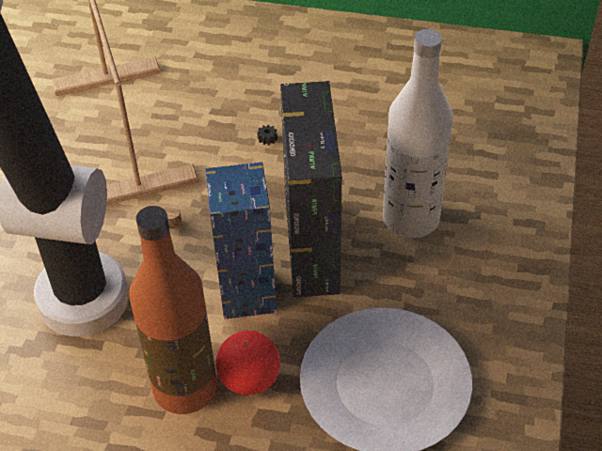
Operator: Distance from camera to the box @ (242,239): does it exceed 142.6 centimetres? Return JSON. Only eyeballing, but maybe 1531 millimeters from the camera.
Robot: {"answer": false}
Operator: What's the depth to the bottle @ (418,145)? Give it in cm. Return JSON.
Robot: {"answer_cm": 121.4}
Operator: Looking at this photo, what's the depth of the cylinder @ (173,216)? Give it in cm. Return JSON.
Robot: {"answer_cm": 134.8}
